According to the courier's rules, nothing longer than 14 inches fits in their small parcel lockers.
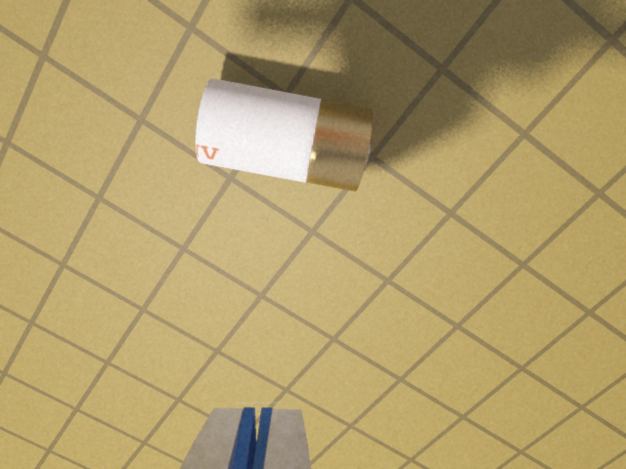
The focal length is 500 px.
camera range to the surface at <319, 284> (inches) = 7.7
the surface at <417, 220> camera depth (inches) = 7.1
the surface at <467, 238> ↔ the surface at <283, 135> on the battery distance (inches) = 3.2
